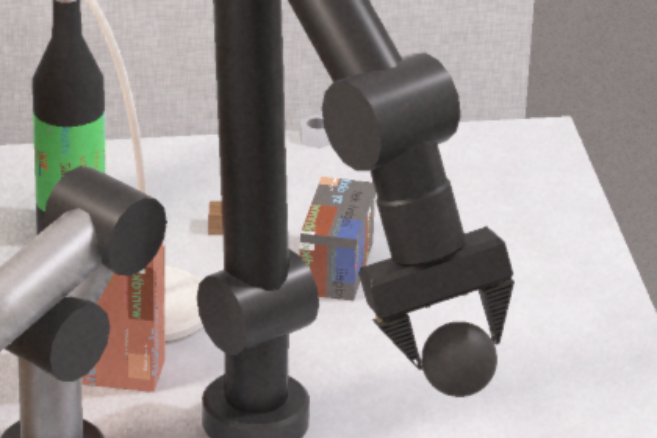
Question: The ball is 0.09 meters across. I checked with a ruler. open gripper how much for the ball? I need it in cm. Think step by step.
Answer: True size = 9.0 cm, as given
So the width is 9.0 cm.
